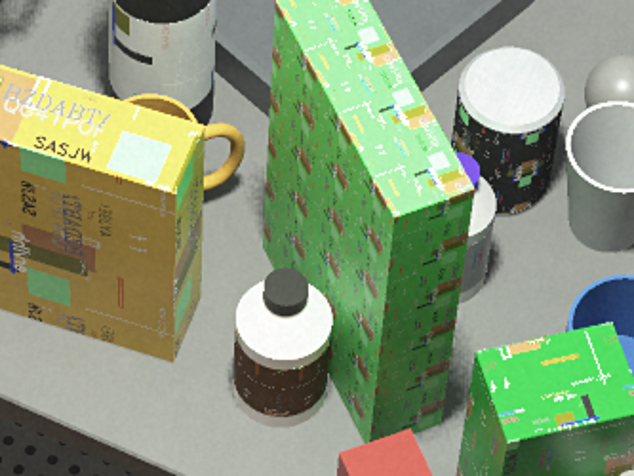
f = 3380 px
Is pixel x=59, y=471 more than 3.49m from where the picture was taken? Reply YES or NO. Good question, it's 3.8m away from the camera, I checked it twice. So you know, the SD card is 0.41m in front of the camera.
YES
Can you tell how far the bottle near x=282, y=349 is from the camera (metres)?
2.86
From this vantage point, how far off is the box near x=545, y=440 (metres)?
2.72
